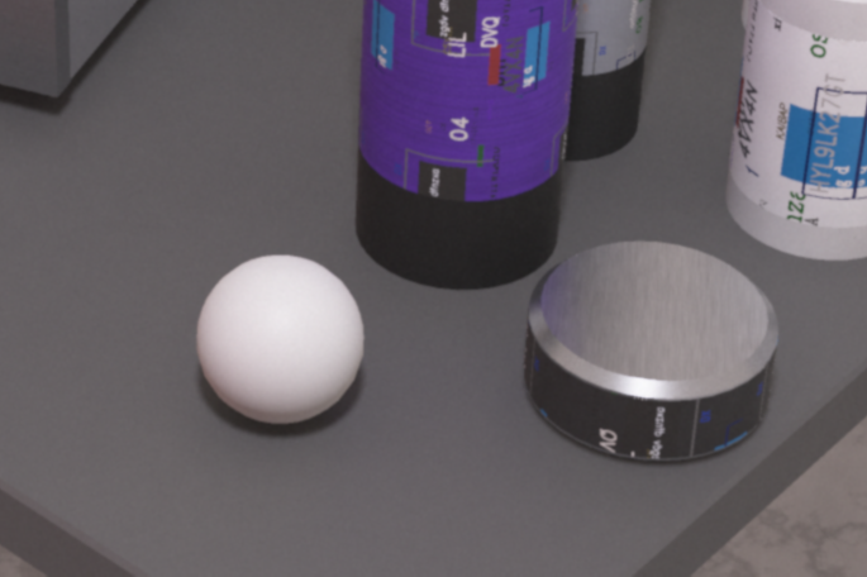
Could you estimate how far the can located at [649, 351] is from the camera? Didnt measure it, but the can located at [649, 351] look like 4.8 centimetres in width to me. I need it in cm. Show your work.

True size ≈ 8.3 cm
Endpoints: (525, 339), (773, 362)
Apparent size = √((773 - 525)² + (362 - 339)²) = 249 px
Focal length ≈ 2880 px
Distance from the camera = focal length · true size / apparent size = 2880 · 8.3 / 249 = 96.0 cm
